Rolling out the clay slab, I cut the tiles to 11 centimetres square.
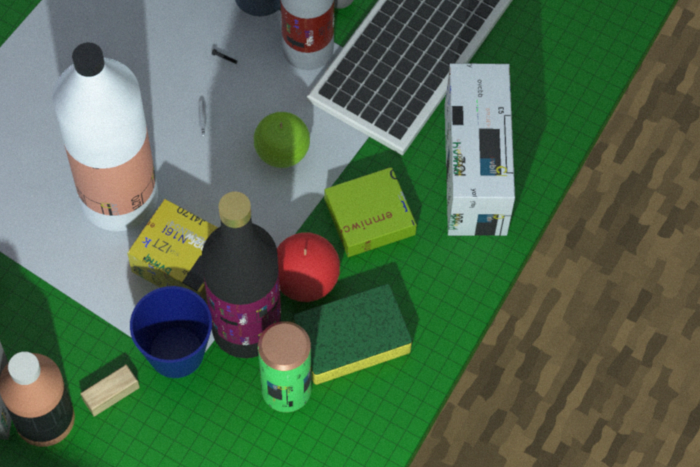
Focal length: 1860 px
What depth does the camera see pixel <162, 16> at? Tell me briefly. 219 centimetres.
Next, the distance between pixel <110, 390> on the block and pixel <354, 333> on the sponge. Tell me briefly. 27 centimetres or so.
